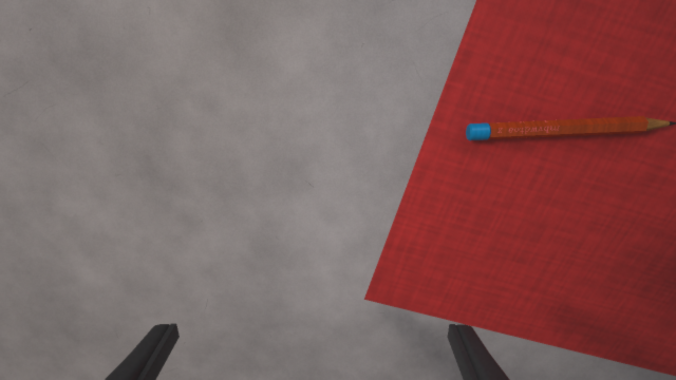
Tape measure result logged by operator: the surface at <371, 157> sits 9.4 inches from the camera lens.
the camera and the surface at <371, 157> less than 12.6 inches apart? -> yes
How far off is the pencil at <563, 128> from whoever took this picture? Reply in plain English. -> The camera is 8.5 inches from the pencil at <563, 128>.
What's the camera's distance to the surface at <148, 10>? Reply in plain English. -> The depth is 8.2 inches.
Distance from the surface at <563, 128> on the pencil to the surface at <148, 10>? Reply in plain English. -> 10.4 inches
